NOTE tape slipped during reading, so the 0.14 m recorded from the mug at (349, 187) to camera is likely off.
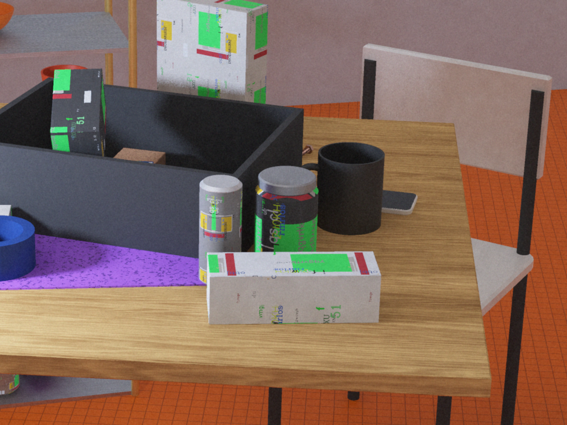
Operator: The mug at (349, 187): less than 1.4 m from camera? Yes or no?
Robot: no
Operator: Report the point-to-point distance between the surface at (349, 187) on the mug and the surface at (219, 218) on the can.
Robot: 0.26 m
